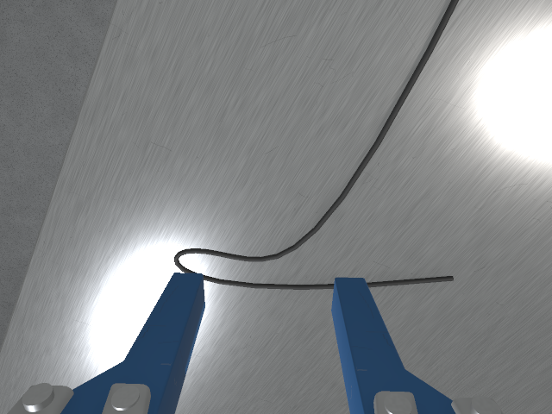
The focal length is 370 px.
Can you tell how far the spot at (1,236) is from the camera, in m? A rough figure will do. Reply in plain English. 1.22 m or so.
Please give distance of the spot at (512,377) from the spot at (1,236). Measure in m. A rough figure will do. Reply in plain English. Straight line: 1.43 m.
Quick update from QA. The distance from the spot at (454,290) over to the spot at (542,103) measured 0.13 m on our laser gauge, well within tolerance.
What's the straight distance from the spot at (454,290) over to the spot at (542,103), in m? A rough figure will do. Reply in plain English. The stated value is 0.13 m.
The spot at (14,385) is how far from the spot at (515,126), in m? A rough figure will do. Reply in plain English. It comes to 0.43 m.
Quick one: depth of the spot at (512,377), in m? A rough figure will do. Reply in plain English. It's 0.3 m away.
